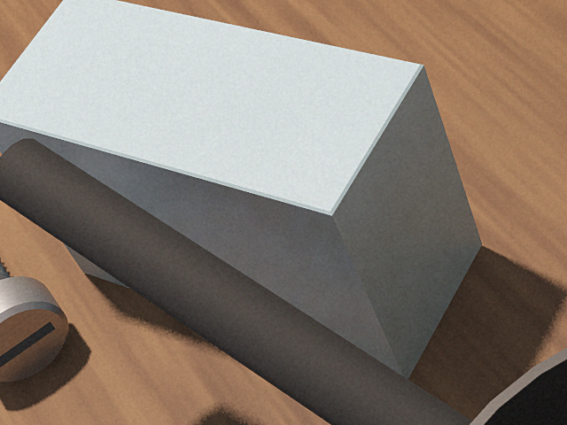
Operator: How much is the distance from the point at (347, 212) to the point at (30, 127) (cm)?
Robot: 12.1
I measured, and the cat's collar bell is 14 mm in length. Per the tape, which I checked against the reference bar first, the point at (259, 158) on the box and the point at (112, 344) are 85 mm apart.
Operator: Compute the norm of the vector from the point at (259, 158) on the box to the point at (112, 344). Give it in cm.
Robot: 8.5
